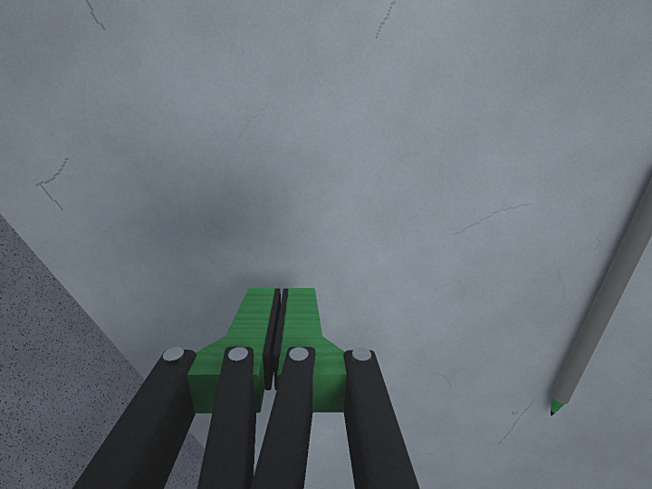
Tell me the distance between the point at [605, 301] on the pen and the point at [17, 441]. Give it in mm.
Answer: 526 mm.
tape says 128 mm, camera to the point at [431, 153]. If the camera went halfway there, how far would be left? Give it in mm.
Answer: 64 mm.
